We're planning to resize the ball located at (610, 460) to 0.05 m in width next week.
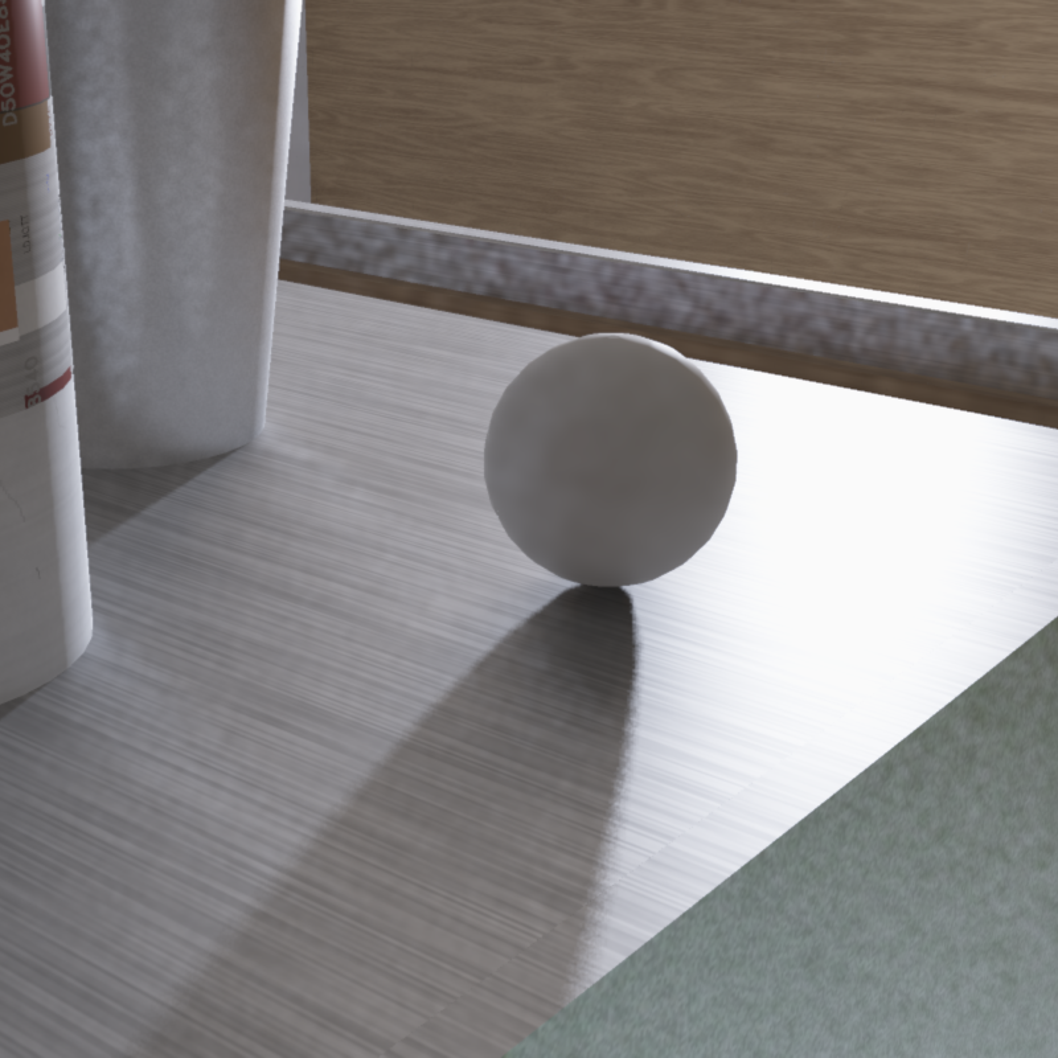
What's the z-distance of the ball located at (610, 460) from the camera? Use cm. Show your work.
Physical span ≈ 3.8 cm
Edge pixels: (484, 460), (737, 460)
Span in pixels = 737 - 484 = 253 px
Focal length ≈ 1800 px
Depth = focal length × physical span / span in pixels = 1800 × 3.8 / 253 = 27.0 cm
